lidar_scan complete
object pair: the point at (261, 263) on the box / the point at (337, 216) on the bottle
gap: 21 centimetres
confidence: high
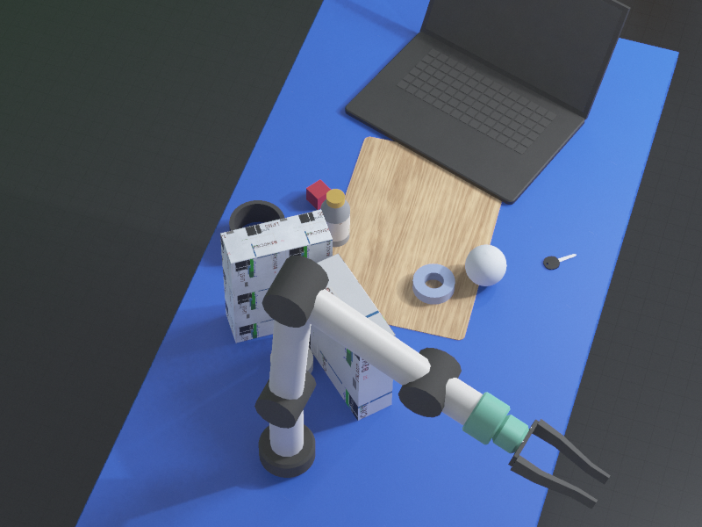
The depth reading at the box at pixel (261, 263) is 241 centimetres.
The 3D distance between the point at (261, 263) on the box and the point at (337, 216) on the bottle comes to 21 centimetres.
